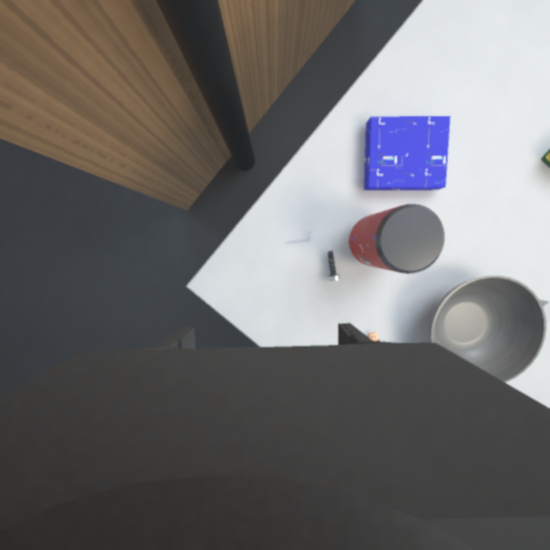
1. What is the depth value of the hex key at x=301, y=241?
384 millimeters.
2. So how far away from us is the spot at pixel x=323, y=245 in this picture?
388 millimeters.
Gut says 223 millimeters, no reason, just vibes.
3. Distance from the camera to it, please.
388 millimeters.
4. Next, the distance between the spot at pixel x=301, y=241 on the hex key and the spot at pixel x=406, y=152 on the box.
181 millimeters.
